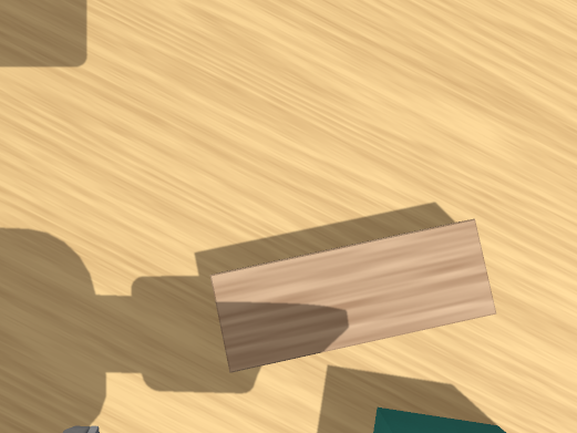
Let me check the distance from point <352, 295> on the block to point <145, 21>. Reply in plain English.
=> Roughly 11.4 cm.
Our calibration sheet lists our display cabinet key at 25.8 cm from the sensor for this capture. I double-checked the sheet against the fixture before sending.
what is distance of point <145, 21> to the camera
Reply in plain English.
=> Around 17.8 cm.
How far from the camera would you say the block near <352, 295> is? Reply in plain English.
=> About 15.3 cm.
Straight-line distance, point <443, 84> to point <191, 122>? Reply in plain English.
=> Estimated: 8.6 cm.
